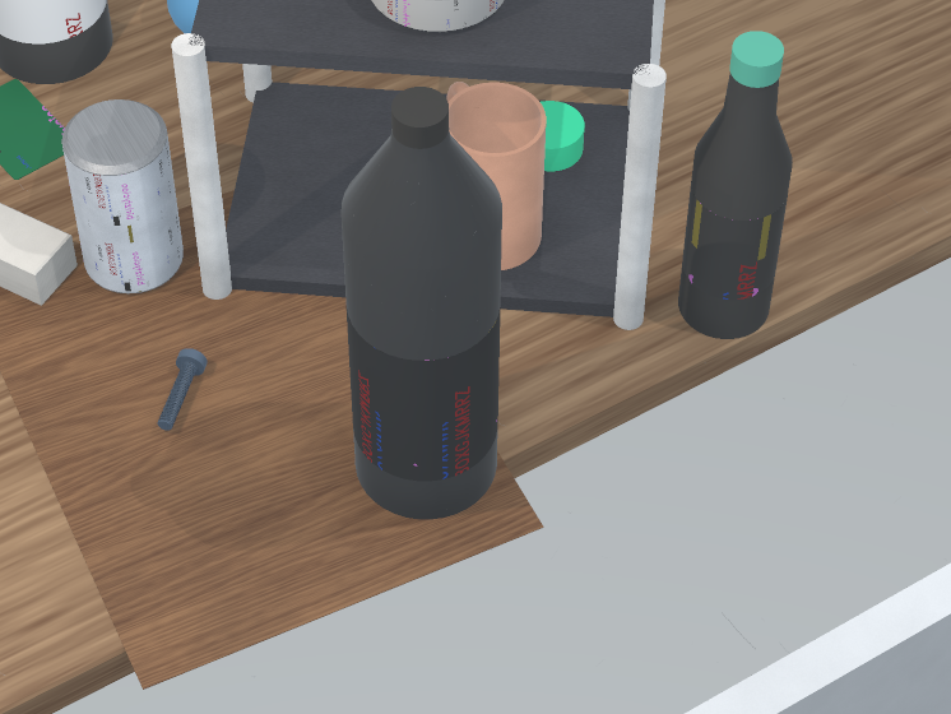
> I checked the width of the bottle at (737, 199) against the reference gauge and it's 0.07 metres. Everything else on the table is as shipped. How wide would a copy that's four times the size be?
0.28 metres
